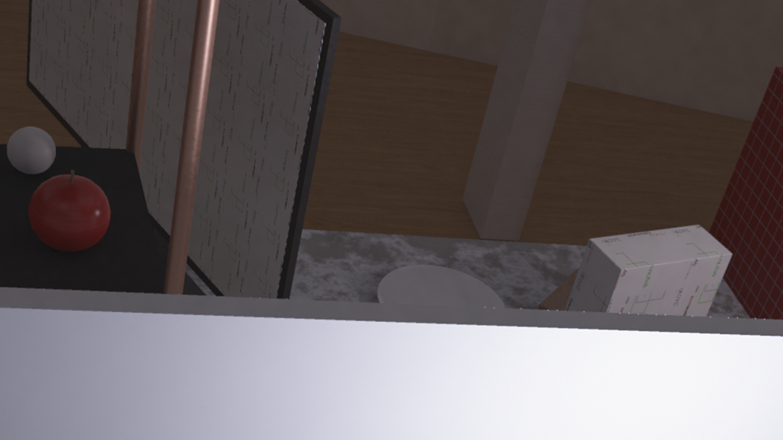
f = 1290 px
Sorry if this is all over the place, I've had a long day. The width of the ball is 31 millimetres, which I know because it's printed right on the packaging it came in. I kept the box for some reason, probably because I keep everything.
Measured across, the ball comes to 31 millimetres.
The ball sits 861 millimetres from the camera.
